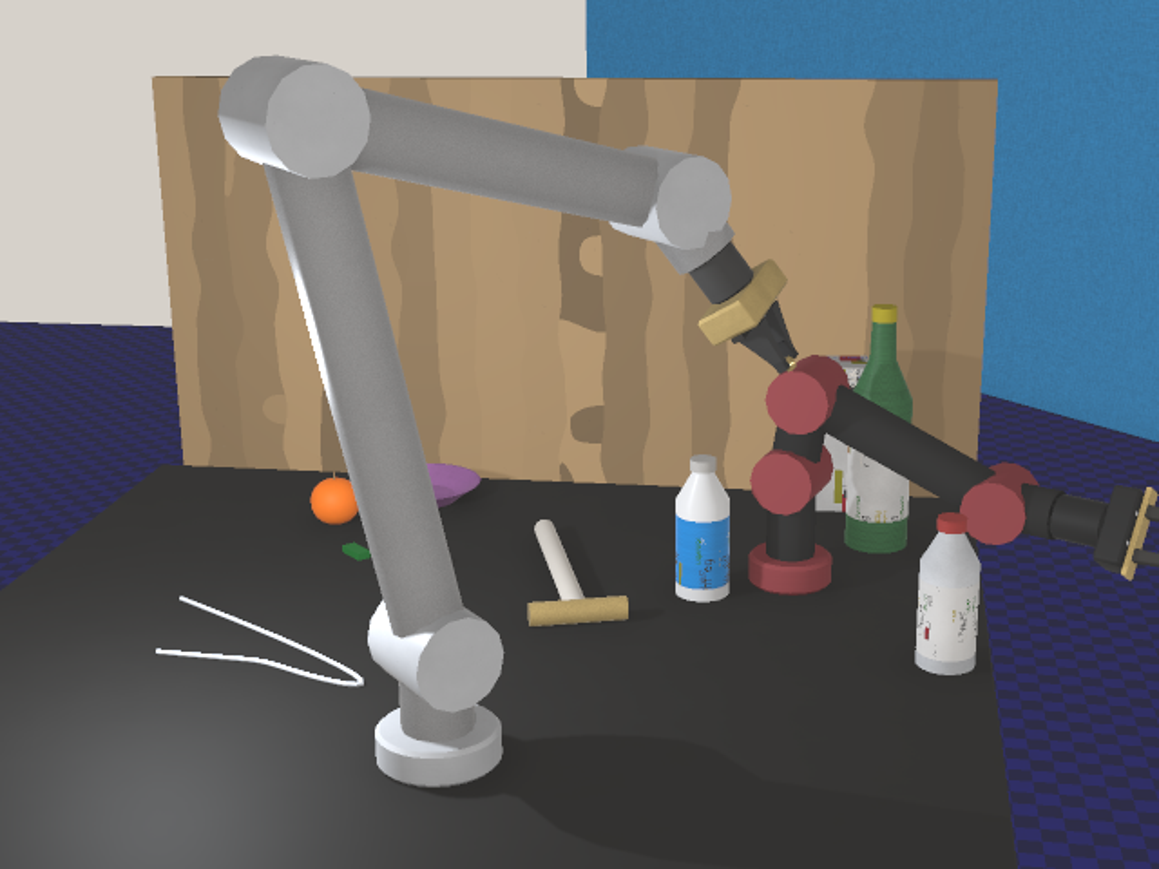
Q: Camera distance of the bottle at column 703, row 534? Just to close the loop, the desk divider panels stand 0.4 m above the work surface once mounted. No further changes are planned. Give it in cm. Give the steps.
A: Real size ≈ 16.9 cm
Edge pixels: (702, 455), (702, 600)
Size in pixels = 600 - 455 = 145 px
Focal length ≈ 1750 px
Distance from the camera = focal length * real size / size in pixels = 1750 * 16.9 / 145 = 204.0 cm
